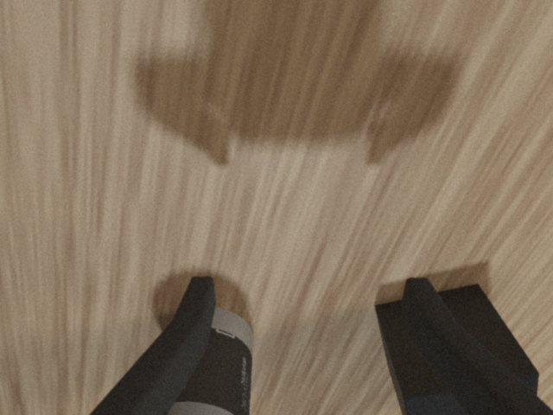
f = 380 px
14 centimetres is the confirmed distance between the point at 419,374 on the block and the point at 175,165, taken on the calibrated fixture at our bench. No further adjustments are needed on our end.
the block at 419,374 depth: 16.6 centimetres
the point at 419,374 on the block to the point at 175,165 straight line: 14 centimetres
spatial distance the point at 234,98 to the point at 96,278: 12 centimetres
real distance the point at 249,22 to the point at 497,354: 16.9 centimetres
